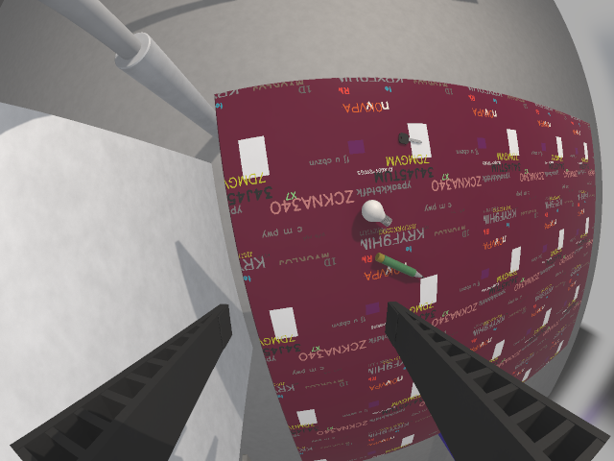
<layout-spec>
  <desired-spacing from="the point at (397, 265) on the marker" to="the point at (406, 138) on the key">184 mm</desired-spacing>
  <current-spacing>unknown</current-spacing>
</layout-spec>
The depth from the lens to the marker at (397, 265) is 437 mm.
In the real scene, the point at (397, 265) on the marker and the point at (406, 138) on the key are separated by 238 mm, point to point.
